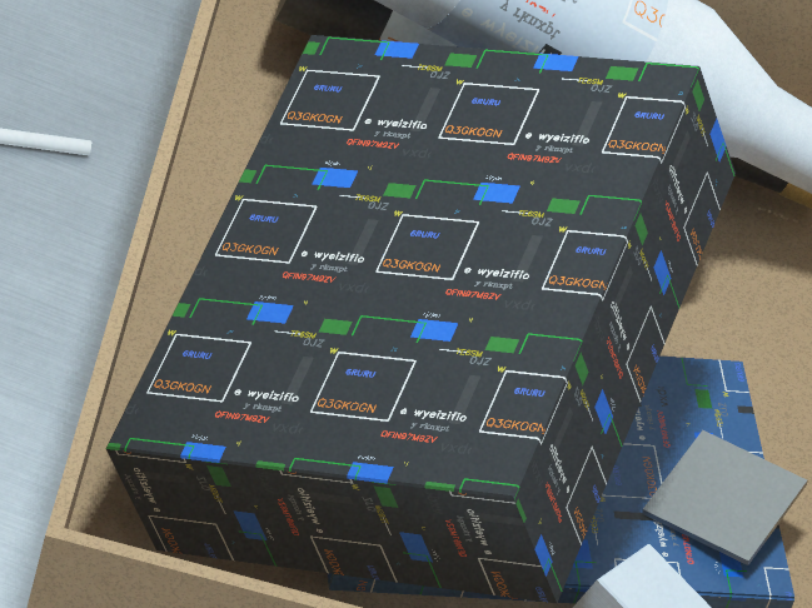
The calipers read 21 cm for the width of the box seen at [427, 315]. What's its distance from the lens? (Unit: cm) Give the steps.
Physical span = 21.0 cm (as stated)
Edge pixels: (220, 221), (643, 397)
Span in the image = sqrt((643 - 220)^2 + (397 - 221)^2) = 458 px
Focal length: about 4730 px
Distance = focal length * physical span / span in the image = 4730 * 21.0 / 458 = 216.9 cm
